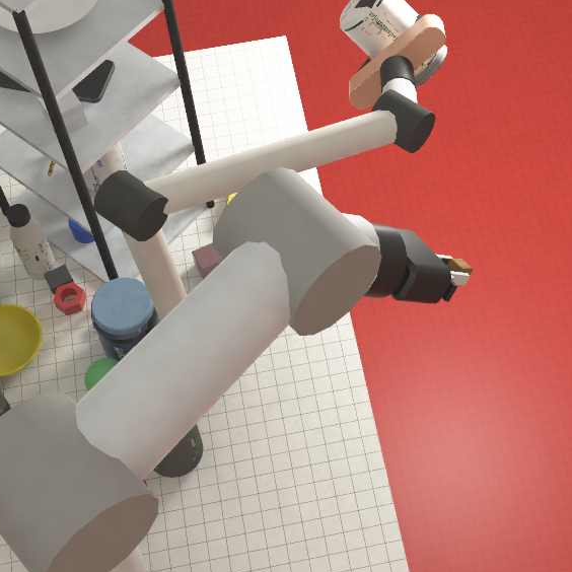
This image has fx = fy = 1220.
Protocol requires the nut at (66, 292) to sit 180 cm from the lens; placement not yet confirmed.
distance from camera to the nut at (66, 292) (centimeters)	174.5
